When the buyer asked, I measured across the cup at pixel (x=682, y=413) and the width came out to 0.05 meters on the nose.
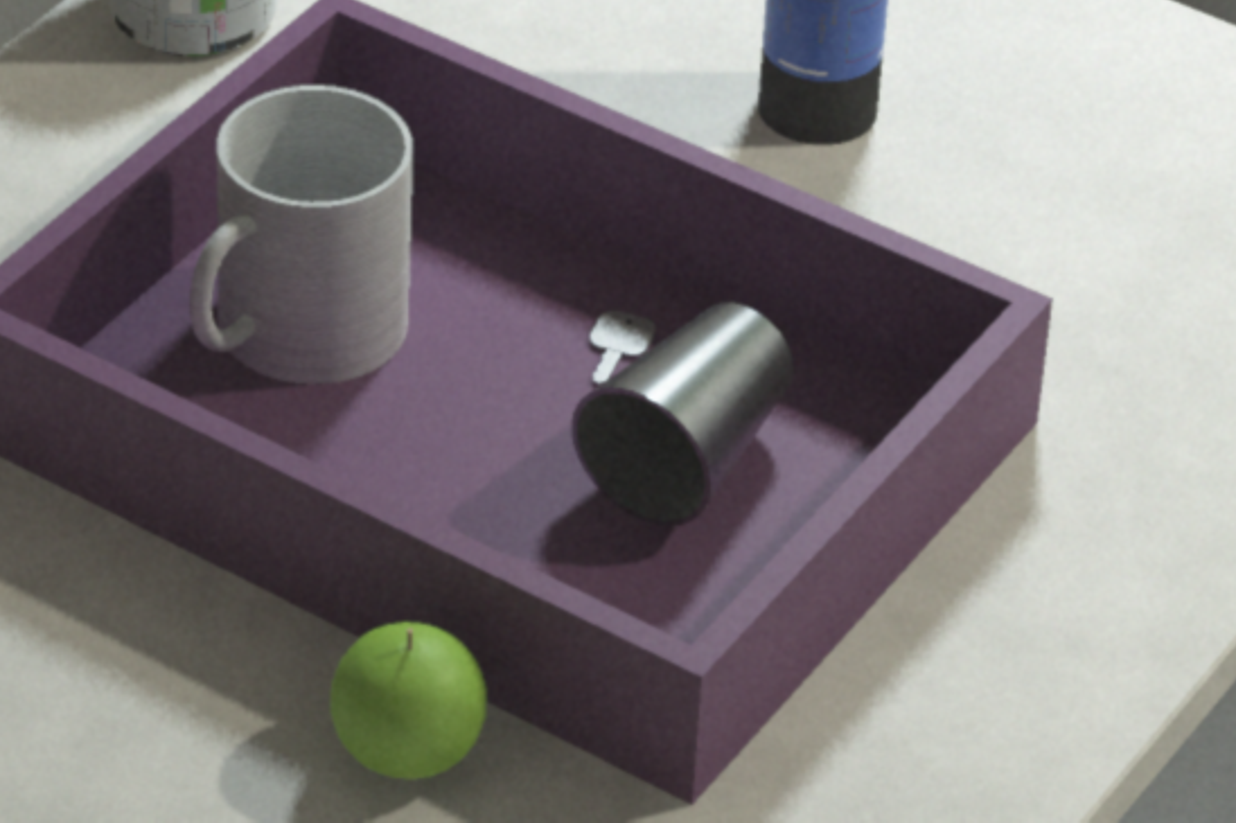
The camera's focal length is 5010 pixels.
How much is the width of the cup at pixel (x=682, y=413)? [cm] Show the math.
True size ≈ 5.0 cm (your figure)
Answer: 5.0 cm
